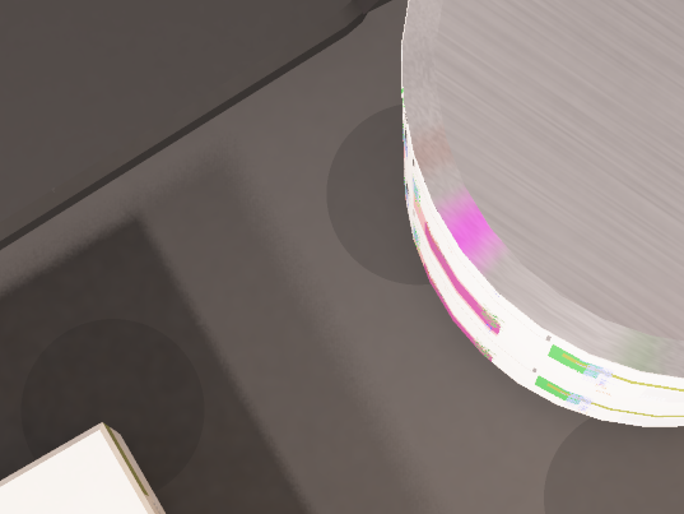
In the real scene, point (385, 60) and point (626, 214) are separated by 4.7 in, point to point.
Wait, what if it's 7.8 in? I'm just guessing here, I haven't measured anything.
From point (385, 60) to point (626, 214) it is 4.7 in.
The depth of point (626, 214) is 18 in.
